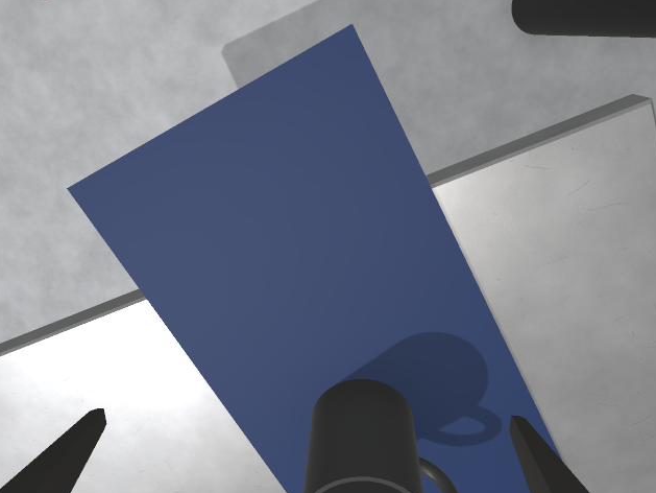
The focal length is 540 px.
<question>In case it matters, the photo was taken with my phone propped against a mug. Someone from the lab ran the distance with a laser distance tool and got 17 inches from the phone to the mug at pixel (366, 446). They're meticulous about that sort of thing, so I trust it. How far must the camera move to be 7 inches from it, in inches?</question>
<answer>That comes to 10 inches.</answer>
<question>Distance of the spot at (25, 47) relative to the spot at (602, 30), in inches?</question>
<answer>Measured in 3D, the distance from the spot at (602, 30) to the spot at (25, 47) is 47.9 inches.</answer>
